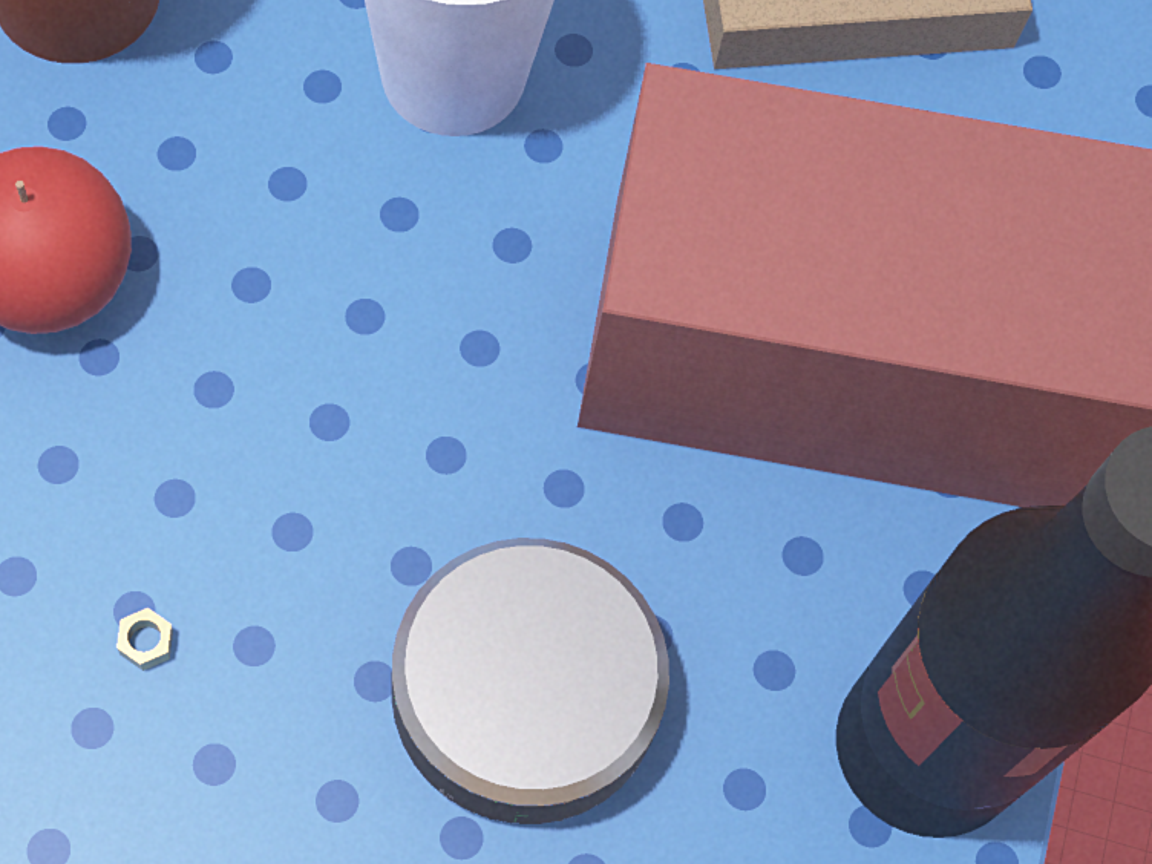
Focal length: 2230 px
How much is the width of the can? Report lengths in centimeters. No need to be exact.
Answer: ~8 centimetres
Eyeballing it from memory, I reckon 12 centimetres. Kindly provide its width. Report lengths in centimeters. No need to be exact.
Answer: ~8 centimetres
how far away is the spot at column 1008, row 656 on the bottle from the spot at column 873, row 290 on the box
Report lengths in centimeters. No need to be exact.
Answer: ~15 centimetres
